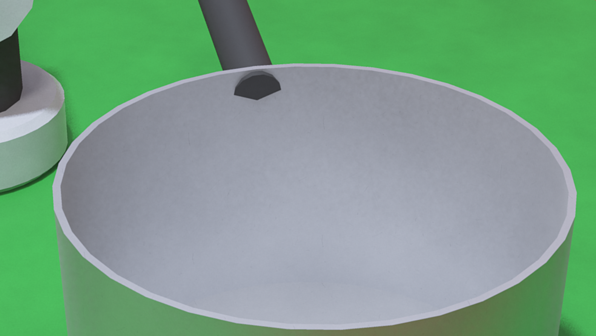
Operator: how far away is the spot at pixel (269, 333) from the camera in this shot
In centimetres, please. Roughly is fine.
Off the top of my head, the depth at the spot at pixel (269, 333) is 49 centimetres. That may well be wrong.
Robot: Estimated at 53 centimetres.
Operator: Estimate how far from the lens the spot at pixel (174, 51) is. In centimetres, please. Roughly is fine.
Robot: Close to 97 centimetres.
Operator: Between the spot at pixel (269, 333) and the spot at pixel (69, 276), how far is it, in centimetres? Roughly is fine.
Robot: Close to 9 centimetres.
